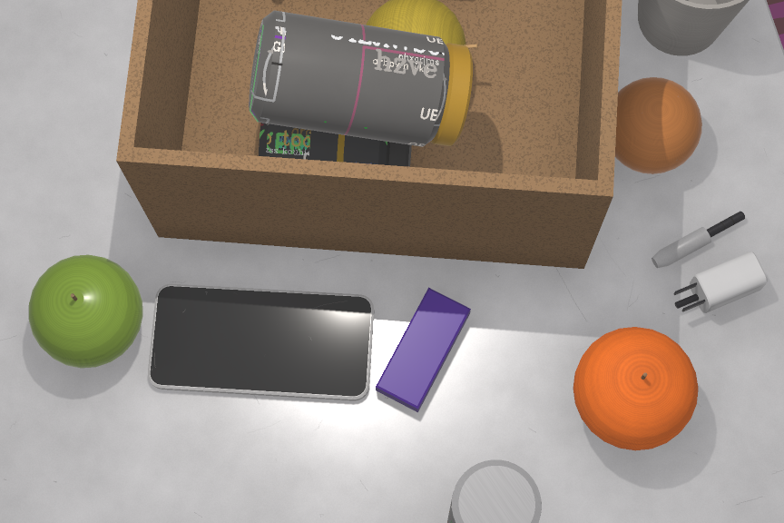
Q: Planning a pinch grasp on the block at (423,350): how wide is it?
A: ~3.4 cm
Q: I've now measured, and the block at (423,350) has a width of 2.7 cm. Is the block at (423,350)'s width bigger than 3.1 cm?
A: nope
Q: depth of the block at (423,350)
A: ~87.7 cm
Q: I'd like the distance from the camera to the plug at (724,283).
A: ~87 cm
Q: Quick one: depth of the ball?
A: ~86.7 cm
